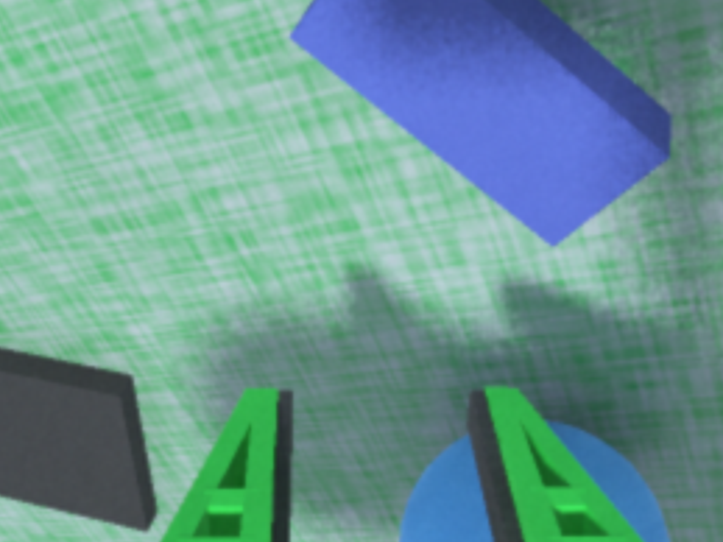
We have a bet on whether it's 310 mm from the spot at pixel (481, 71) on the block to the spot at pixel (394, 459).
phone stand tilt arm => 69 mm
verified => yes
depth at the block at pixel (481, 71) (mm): 162
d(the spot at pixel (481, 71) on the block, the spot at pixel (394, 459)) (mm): 119
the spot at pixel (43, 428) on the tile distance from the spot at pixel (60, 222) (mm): 69
